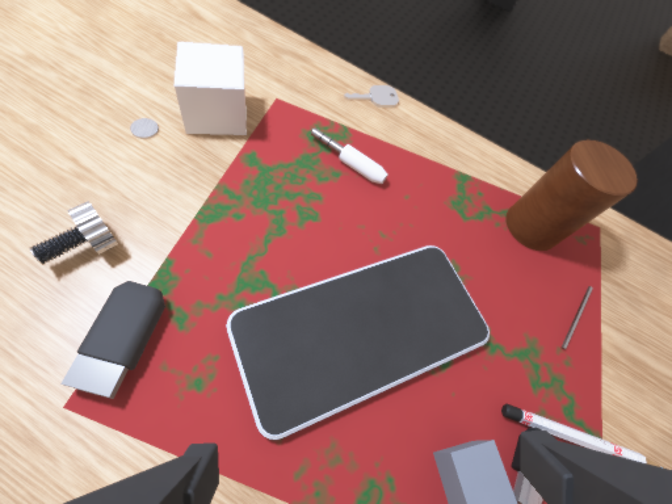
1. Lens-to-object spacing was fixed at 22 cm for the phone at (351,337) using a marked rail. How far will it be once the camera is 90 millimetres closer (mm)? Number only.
130
